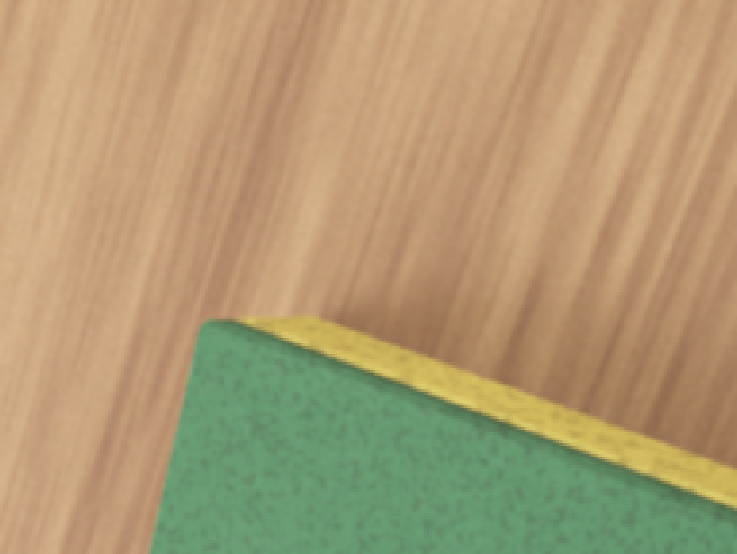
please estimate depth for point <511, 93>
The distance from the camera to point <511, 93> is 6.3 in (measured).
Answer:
6.3 in
